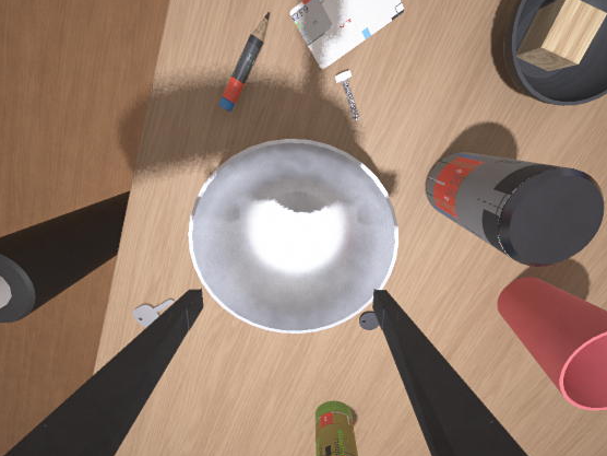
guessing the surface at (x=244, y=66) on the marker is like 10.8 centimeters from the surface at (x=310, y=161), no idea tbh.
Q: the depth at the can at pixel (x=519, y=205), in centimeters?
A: 16.7
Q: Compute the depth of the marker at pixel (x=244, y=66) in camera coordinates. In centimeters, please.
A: 23.9
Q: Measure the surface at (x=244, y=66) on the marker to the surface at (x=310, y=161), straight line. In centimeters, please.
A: 10
